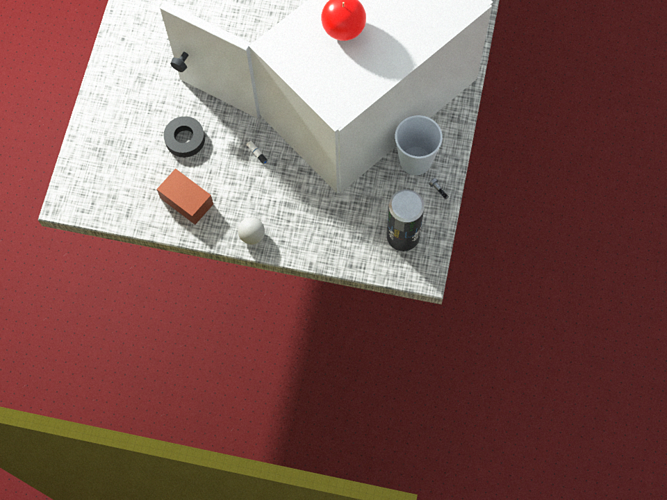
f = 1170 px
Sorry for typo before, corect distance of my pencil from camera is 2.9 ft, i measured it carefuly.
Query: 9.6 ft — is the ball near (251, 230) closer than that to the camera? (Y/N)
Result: Y
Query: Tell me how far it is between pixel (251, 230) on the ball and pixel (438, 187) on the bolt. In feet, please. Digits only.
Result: 1
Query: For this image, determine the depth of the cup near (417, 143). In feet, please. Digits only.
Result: 6.3
